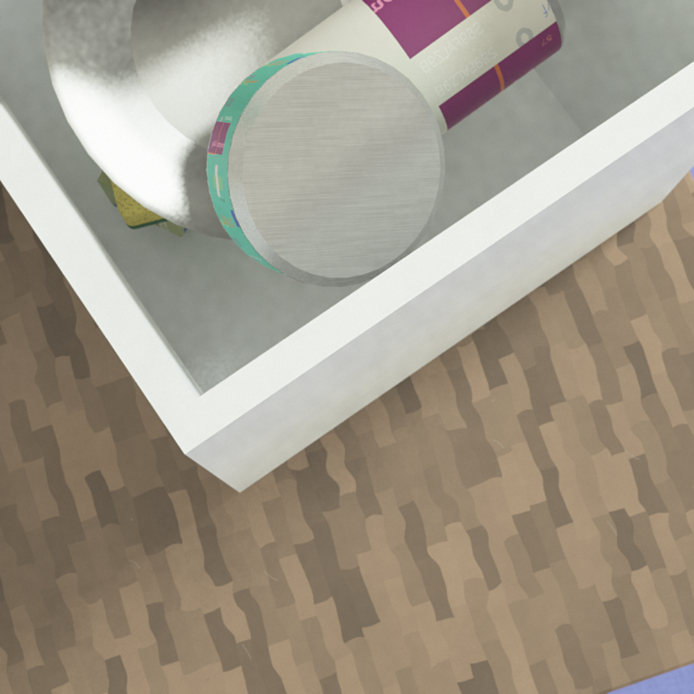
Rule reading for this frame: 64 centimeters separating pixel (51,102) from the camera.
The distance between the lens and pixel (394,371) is 56 centimeters.
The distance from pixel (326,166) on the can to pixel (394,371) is 14 centimeters.
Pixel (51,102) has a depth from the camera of 64 centimeters.
